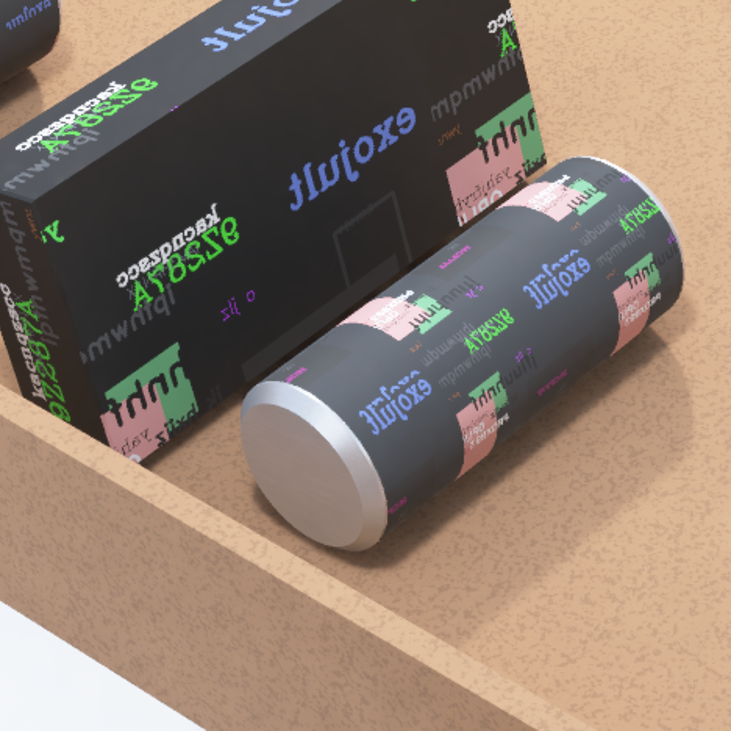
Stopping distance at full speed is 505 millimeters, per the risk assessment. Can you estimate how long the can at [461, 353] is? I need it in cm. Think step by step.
Depth: about 92.1 cm
Opposite edges: (269, 498), (662, 204)
Apparent size = sqrt((662 - 269)^2 + (498 - 204)^2) = 491 px
Focal length: about 3330 px
Real size = depth * apparent size / focal length = 92.1 * 491 / 3330 = 13.6 cm
